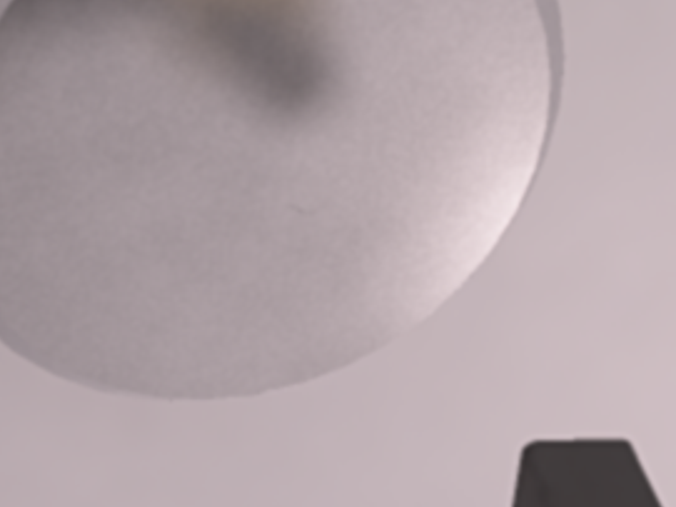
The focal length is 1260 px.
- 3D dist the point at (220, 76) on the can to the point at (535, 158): 47 mm.
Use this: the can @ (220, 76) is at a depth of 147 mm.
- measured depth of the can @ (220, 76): 147 mm.
